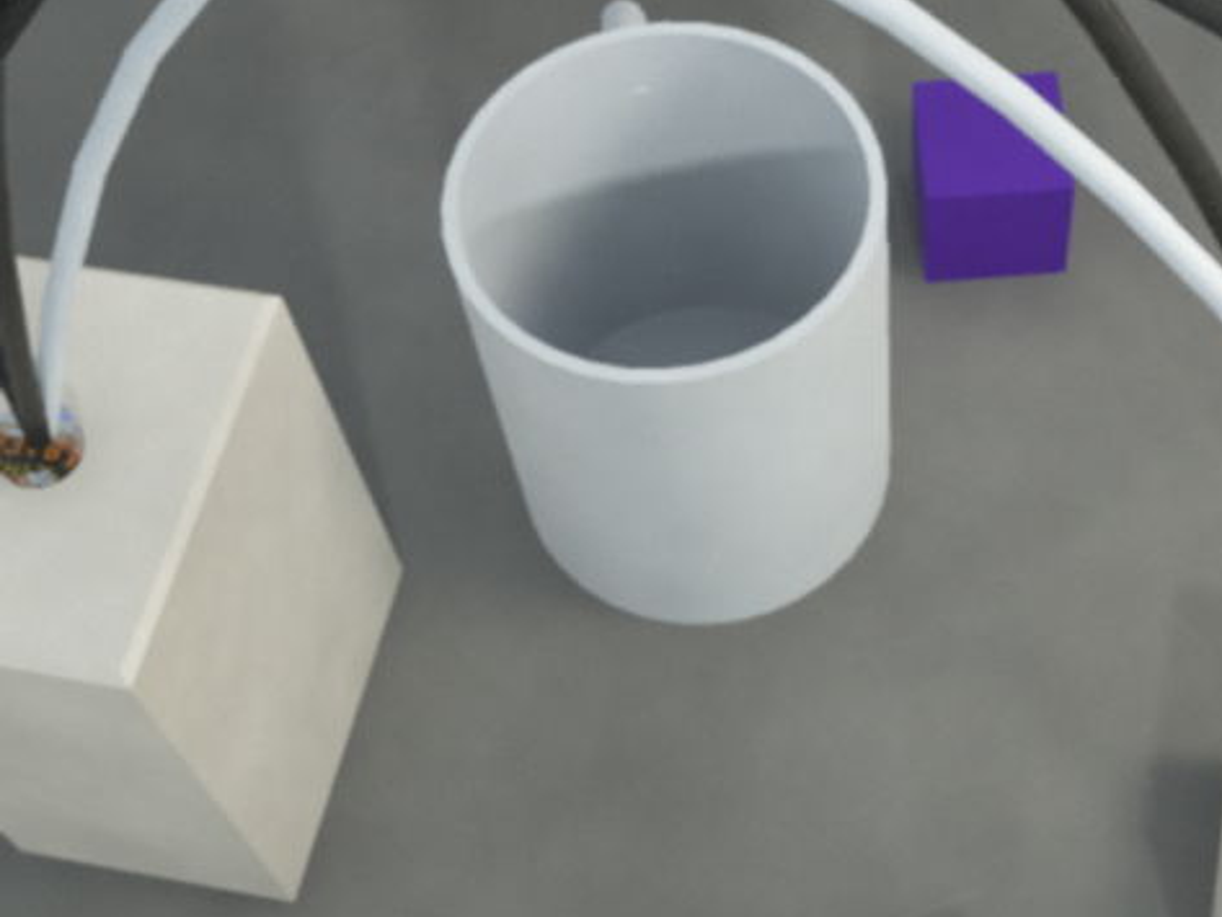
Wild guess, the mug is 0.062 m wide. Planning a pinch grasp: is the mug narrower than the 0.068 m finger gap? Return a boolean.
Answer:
False
